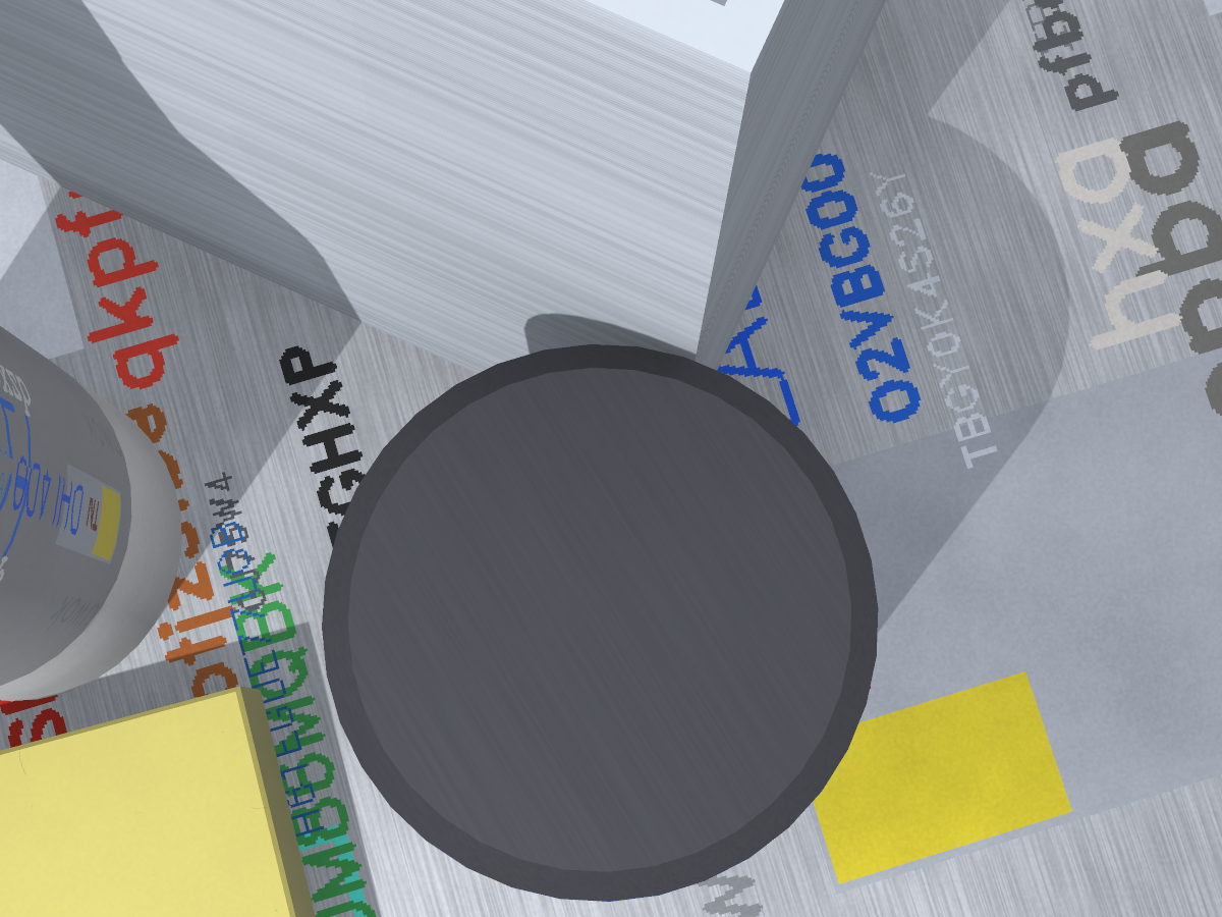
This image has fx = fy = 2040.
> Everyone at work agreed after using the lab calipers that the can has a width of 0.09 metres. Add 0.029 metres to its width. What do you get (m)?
0.119
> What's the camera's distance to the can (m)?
0.329
